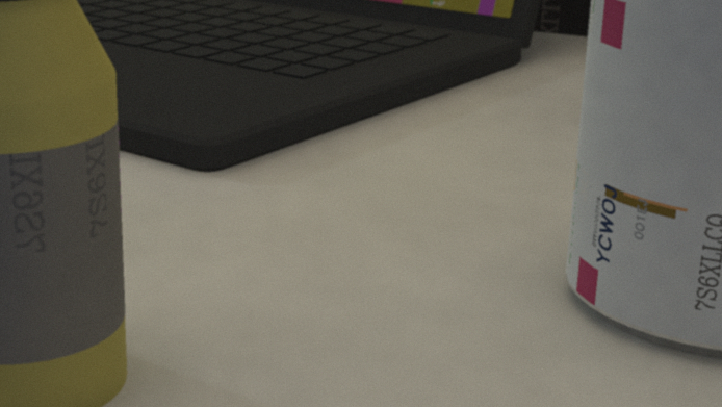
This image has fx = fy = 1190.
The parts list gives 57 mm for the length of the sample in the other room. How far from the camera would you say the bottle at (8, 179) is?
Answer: 219 mm
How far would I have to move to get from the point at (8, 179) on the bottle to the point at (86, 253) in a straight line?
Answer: 24 mm
